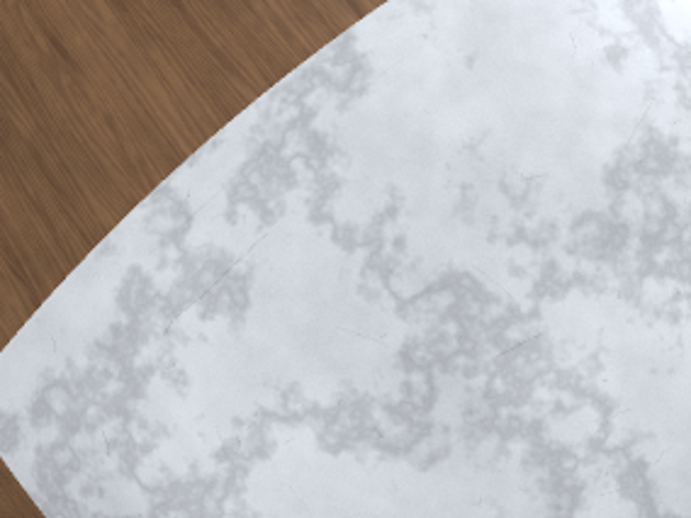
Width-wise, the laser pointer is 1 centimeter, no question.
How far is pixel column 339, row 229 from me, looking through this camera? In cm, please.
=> 25.2
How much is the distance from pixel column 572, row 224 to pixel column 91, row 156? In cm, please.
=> 83
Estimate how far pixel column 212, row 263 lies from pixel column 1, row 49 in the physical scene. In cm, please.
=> 93.8
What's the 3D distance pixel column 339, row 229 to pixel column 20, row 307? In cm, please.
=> 83.2
